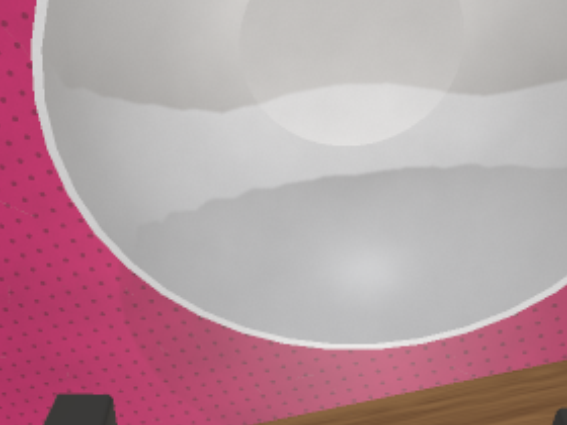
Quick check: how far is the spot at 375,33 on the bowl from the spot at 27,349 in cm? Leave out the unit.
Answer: 23
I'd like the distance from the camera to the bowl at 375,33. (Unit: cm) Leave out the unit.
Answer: 24
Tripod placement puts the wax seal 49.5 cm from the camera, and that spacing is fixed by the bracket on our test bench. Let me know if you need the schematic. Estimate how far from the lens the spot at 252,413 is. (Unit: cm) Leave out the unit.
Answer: 36.5
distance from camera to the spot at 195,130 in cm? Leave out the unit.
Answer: 25.3
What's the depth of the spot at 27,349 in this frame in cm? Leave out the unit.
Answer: 34.1
